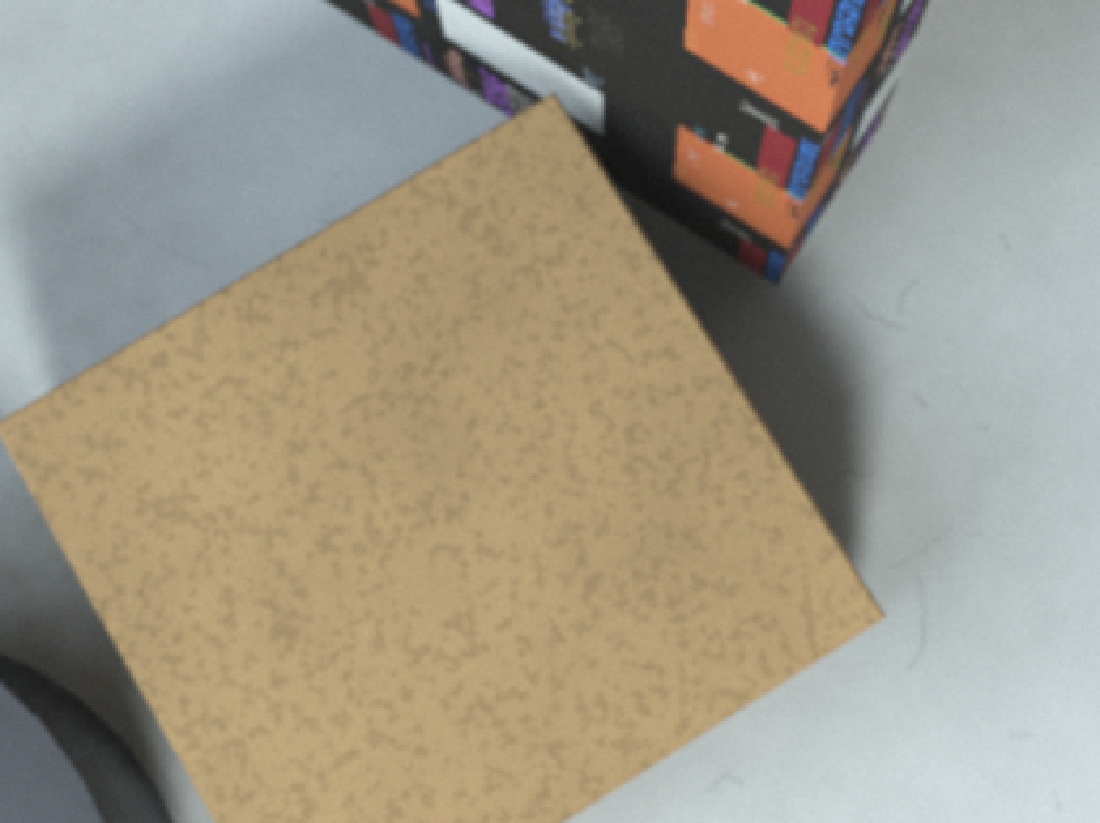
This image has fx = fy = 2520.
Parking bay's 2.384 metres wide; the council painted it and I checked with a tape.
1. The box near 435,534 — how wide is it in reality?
0.142 metres
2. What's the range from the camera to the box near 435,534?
0.54 metres
